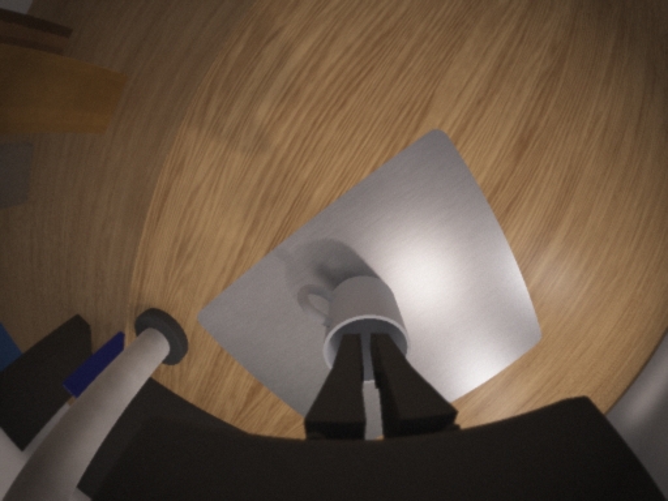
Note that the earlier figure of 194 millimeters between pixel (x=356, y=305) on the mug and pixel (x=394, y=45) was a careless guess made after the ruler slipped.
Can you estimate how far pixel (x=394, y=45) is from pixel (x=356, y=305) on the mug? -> 261 millimeters
